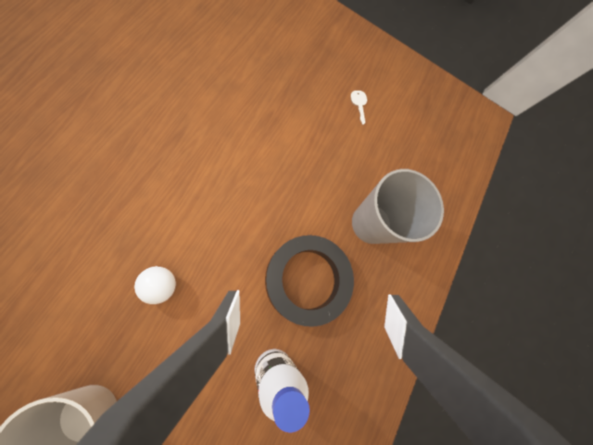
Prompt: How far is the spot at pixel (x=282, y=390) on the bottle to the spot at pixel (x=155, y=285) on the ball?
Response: 178 mm.

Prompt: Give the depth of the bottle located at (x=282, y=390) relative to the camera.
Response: 249 mm.

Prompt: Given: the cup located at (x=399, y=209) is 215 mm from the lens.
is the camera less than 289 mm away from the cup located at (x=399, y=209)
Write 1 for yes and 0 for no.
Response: 1

